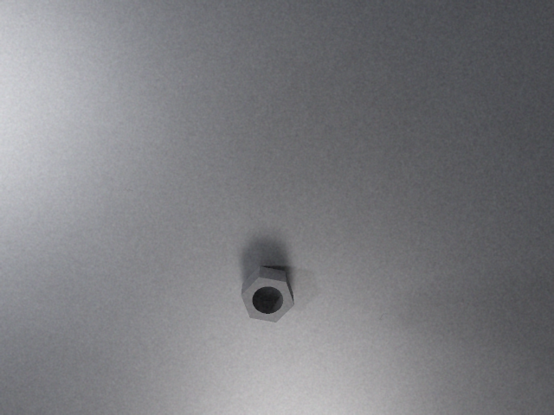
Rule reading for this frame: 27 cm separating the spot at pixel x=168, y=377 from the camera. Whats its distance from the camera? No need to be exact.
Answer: The spot at pixel x=168, y=377 has a depth from the camera of 27 cm.
